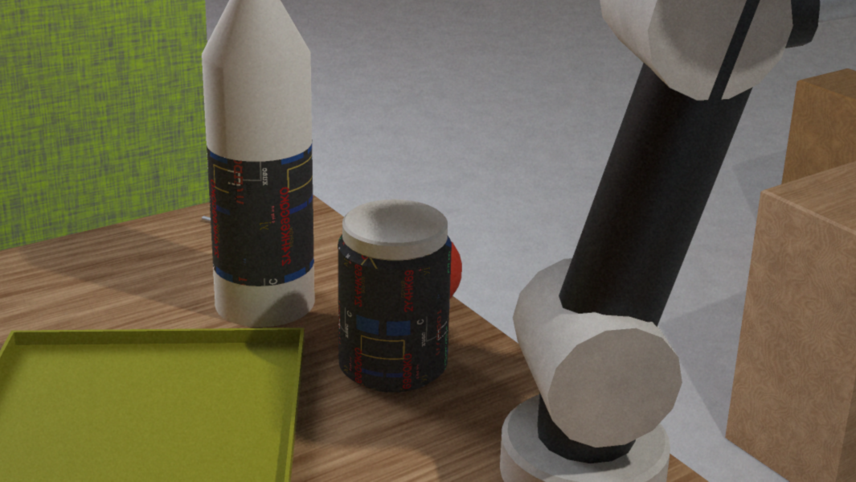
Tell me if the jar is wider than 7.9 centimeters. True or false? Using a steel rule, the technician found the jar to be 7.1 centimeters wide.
False
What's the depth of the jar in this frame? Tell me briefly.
It's 72.9 centimeters away.
